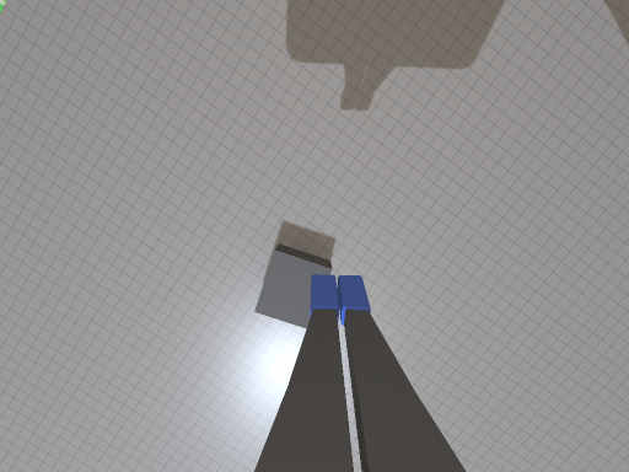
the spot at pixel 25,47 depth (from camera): 23.3 cm
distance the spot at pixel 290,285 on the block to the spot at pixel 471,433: 21.1 cm
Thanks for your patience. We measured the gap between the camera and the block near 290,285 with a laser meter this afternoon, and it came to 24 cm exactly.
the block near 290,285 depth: 24 cm
